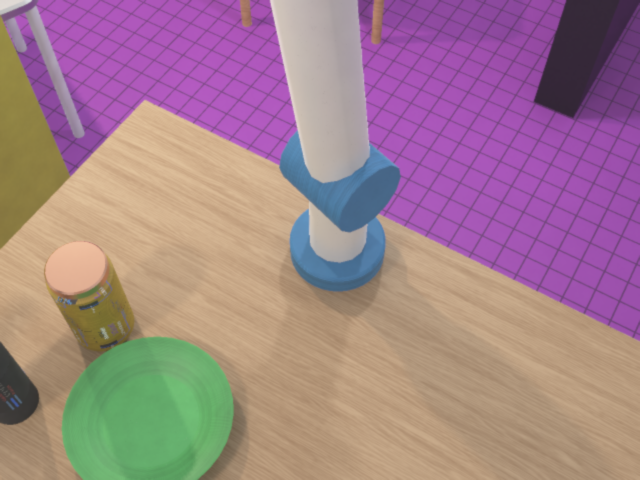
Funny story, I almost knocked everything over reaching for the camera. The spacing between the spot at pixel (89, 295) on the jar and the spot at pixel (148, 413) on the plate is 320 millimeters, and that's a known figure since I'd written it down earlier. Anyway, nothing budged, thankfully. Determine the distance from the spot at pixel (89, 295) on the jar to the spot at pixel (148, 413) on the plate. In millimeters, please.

320

